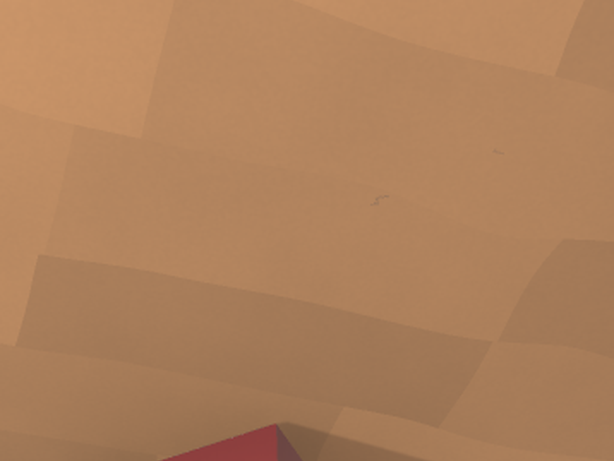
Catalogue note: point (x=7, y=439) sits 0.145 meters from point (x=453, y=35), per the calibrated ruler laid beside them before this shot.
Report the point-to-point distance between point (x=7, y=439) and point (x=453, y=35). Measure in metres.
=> 0.145 meters
